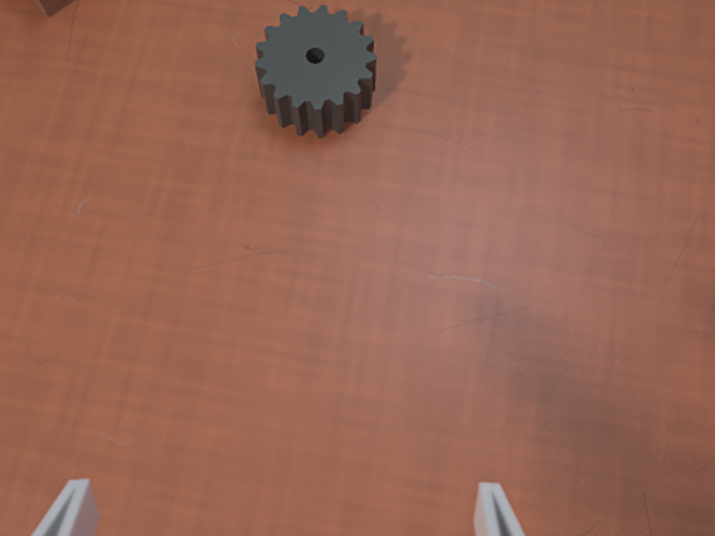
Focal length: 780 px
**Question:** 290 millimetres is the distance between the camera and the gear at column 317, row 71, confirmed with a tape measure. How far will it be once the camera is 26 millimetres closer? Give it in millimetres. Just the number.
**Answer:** 264

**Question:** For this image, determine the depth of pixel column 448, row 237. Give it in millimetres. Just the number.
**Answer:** 291

